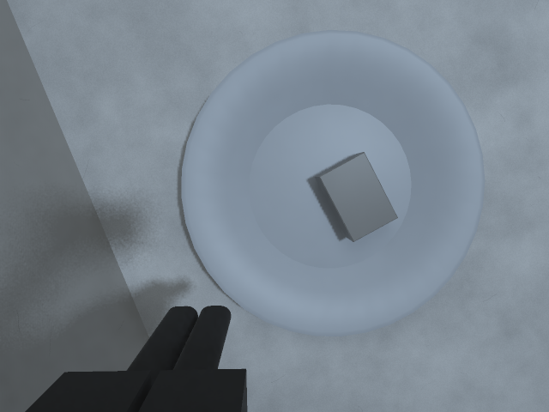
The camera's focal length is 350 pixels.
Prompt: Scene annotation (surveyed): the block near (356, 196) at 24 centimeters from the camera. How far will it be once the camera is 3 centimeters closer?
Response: That comes to 21 centimeters.

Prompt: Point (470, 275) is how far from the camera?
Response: The depth is 27.4 centimeters.

